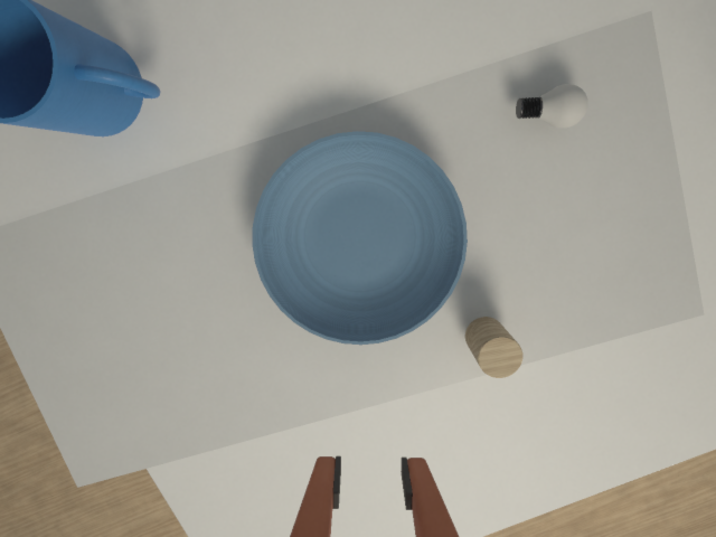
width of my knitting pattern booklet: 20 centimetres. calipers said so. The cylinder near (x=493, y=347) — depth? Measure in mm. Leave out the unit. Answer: 388
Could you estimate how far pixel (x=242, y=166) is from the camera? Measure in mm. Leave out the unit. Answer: 416
